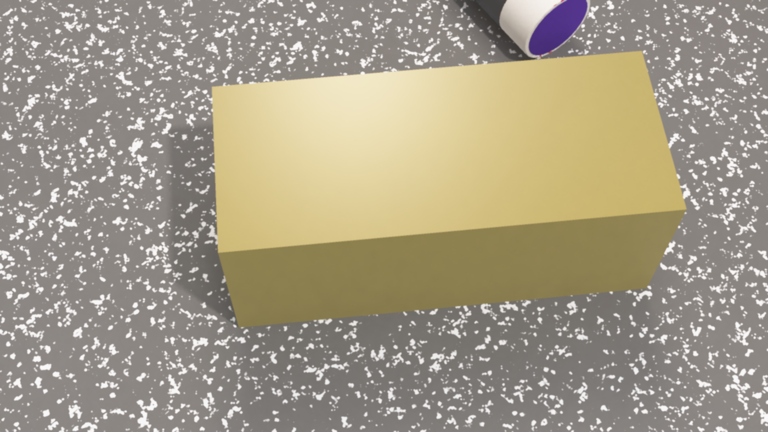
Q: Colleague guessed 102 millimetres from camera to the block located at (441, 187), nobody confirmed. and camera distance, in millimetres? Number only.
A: 271
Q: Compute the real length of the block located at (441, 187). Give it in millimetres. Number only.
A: 116
